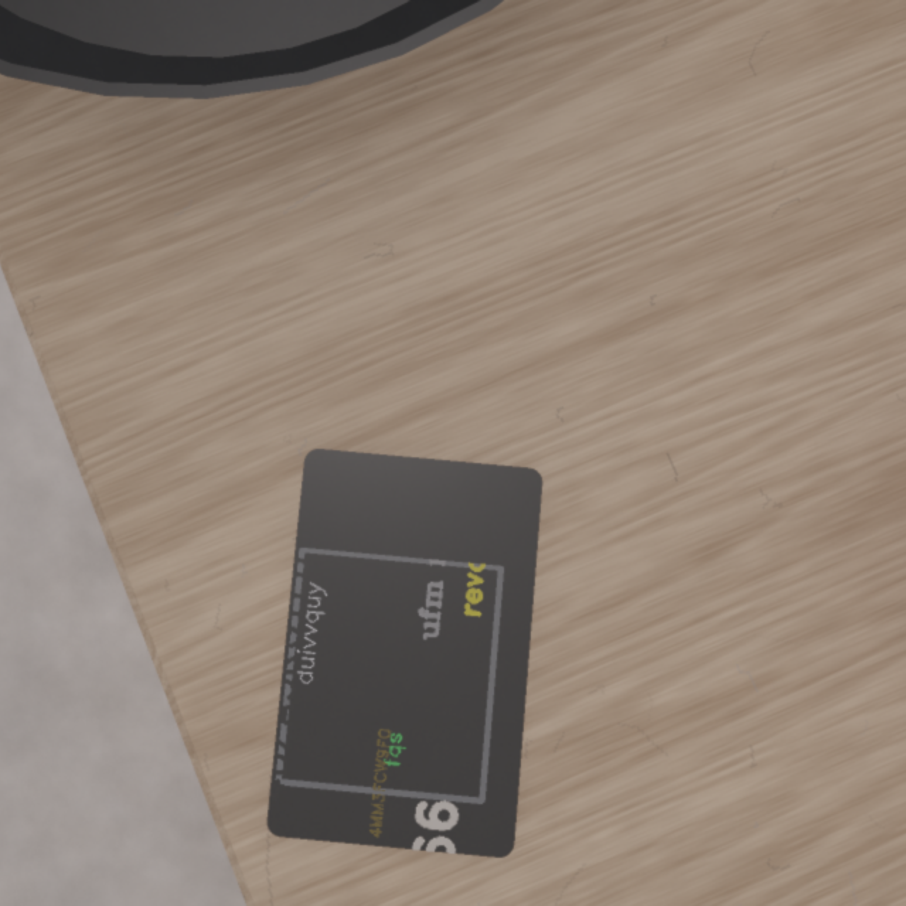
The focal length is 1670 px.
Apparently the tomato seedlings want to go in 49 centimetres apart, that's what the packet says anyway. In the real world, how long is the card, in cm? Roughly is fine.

approximately 9 centimetres

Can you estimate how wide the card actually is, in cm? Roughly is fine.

approximately 5 centimetres

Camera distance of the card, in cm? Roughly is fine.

approximately 37 centimetres

